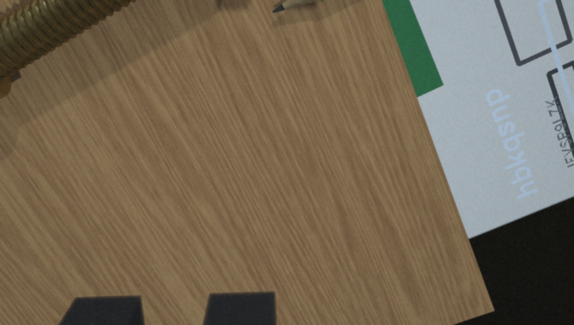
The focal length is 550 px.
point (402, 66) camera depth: 24 centimeters
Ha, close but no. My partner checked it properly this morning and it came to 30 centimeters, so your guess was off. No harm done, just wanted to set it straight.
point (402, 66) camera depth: 30 centimeters
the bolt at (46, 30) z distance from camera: 26 centimeters
